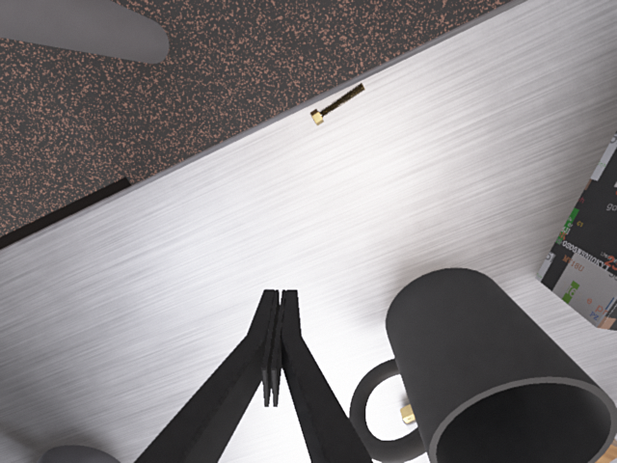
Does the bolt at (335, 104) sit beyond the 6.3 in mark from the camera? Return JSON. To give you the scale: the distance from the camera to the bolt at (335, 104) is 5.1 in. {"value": false}
